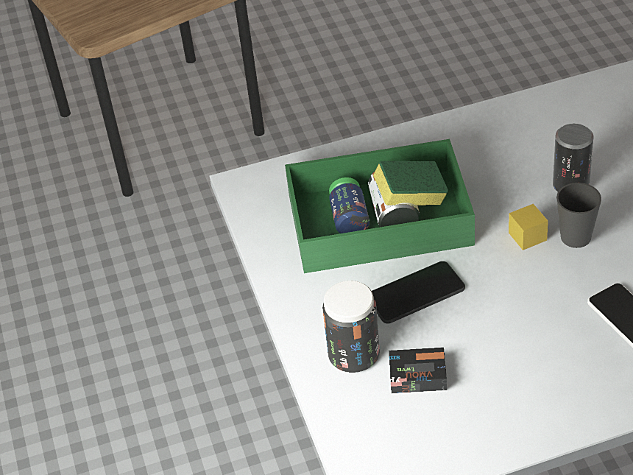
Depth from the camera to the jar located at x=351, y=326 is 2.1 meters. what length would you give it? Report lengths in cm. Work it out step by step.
Distance from the camera = 210.0 cm (your figure)
Opposite edges: (346, 280), (356, 372)
Size in pixels = √((356 − 346)² + (372 − 280)²) = 93 px
Focal length ≈ 1340 px
Real size = distance from the camera × size in pixels ÷ focal length = 210.0 × 93 ÷ 1340 = 14.6 cm
